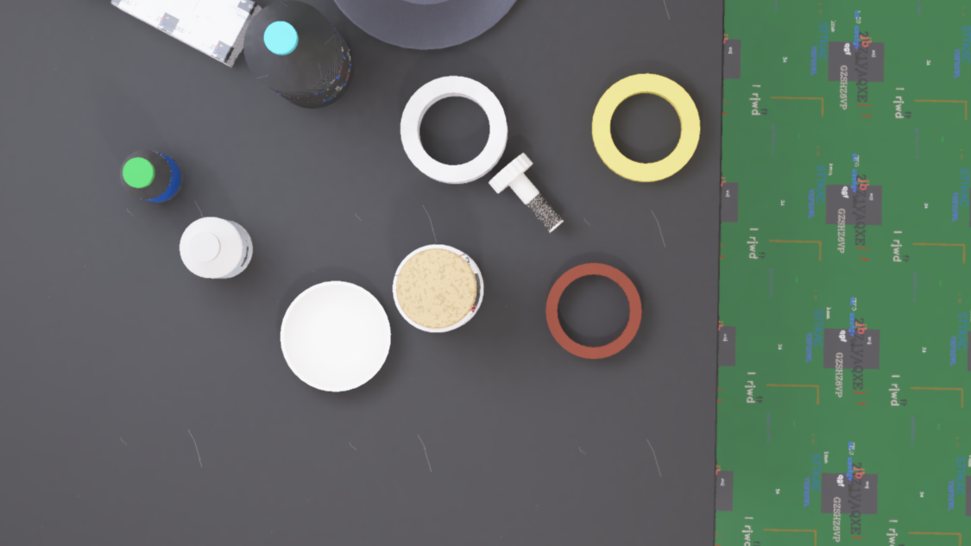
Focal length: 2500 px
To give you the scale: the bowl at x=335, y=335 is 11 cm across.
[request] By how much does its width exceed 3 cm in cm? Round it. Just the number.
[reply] 8
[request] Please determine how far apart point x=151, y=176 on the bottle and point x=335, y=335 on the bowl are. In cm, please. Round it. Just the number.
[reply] 26
